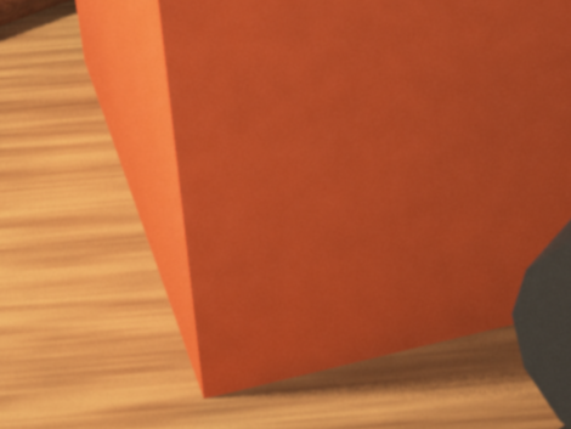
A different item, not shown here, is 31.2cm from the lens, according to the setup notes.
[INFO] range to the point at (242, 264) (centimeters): 64.6
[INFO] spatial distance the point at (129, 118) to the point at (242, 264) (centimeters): 9.2
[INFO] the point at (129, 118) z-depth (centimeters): 71.2
